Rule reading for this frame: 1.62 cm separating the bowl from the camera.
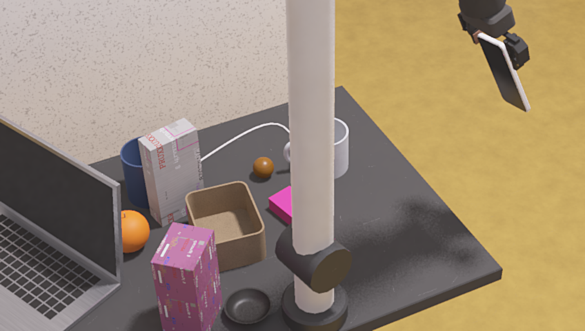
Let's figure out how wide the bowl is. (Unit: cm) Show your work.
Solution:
1.62 cm can't be right, so I'll go by the picture.
Distance from the camera ≈ 162.3 cm
Edges: (224, 305), (272, 305)
Apparent span = 272 − 224 = 48 px
Focal length ≈ 1000 px
True span = distance from the camera × apparent span / focal length = 162.3 × 48 / 1000 = 7.8 cm
